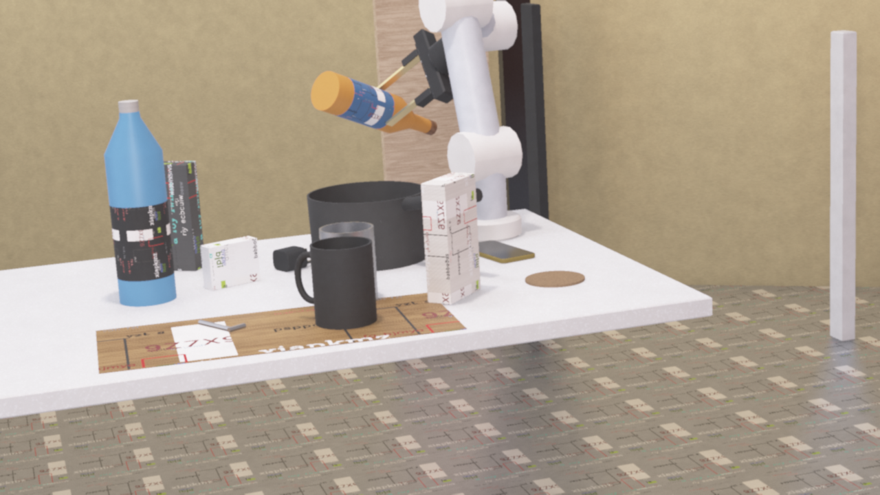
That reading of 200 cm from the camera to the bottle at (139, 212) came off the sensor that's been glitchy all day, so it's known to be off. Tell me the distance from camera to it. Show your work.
True size: about 31.3 cm
Opposite edges: (127, 100), (149, 305)
Apparent size = sqrt((149 - 127)^2 + (305 - 100)^2) = 206 px
Focal length: about 1480 px
Distance = focal length * true size / apparent size = 1480 * 31.3 / 206 = 224.9 cm
